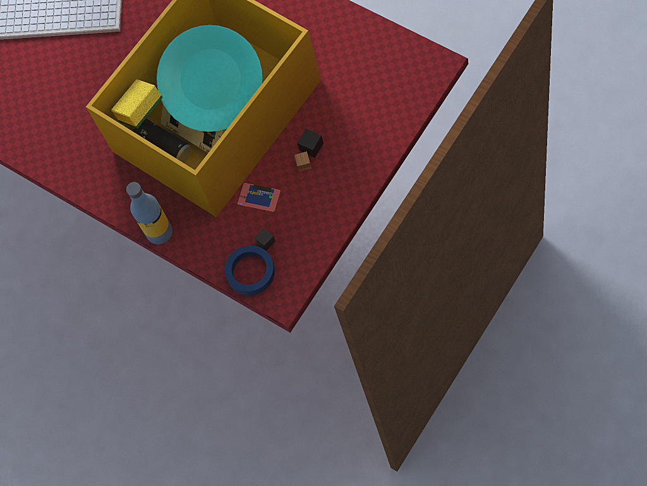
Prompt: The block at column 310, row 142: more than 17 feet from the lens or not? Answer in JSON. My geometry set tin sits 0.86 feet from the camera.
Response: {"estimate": false}

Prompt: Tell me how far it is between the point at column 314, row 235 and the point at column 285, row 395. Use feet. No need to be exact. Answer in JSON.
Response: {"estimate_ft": 3}

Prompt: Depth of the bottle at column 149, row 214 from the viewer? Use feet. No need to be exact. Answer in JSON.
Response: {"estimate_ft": 10}

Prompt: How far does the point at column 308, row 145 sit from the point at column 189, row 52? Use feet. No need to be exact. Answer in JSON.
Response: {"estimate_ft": 1}

